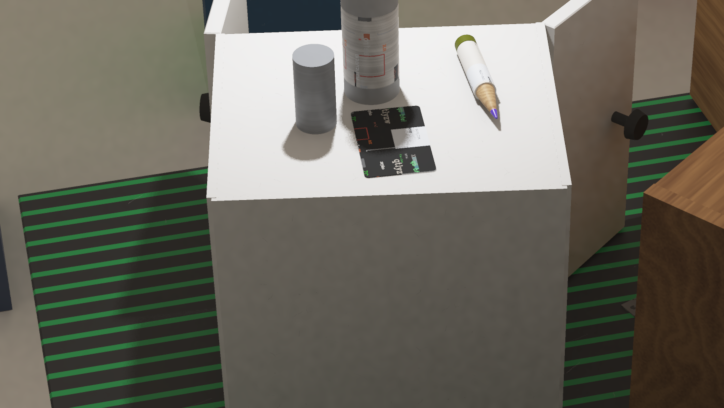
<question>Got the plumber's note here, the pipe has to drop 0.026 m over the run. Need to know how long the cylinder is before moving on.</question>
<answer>Approximately 0.07 m.</answer>
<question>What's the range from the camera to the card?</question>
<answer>Roughly 1.61 m.</answer>
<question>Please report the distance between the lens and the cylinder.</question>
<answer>It's roughly 1.6 m from the lens.</answer>
